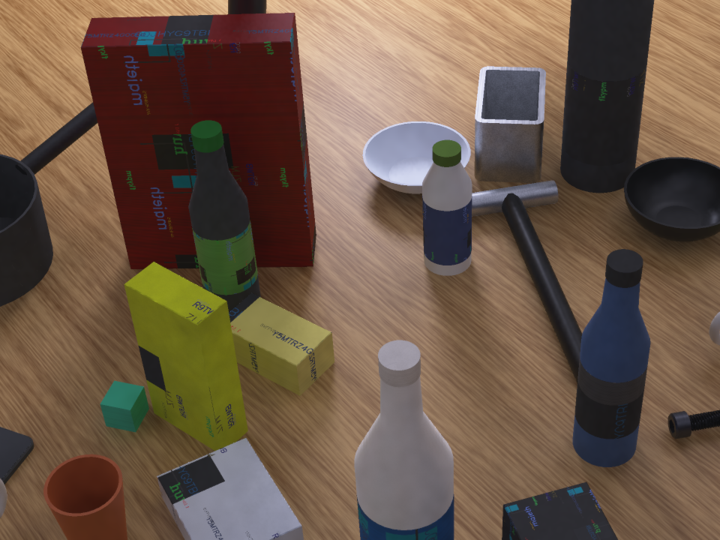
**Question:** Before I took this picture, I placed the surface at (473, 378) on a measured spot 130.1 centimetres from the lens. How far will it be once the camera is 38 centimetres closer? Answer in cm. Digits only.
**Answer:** 92.1

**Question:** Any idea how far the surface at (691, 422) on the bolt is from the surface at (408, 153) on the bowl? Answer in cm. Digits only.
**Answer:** 52.5

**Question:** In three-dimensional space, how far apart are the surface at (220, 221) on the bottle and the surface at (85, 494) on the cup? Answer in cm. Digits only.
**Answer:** 30.1

